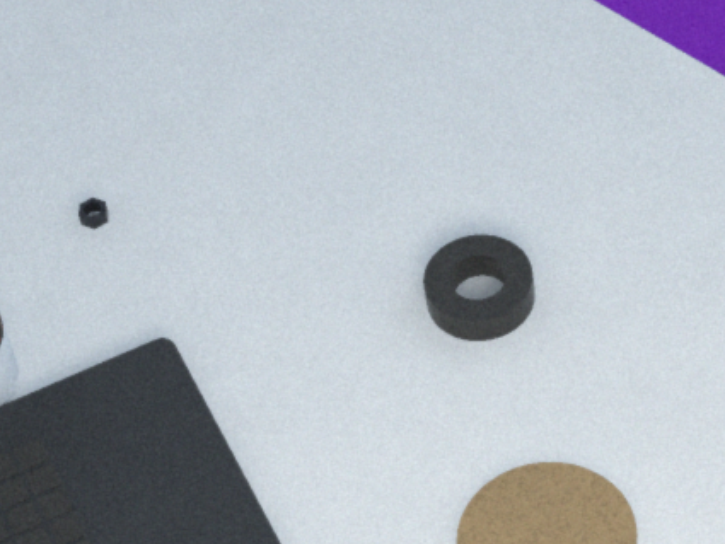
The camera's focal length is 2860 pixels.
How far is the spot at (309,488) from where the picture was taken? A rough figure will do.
1.6 meters
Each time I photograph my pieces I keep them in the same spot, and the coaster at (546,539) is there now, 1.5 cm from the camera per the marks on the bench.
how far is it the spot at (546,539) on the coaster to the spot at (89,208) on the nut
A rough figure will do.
0.4 meters
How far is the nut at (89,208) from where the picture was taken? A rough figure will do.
1.7 meters
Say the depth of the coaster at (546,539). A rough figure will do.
I think there's been a mix-up: it looks like 1.5 meters, not 1.5 cm.
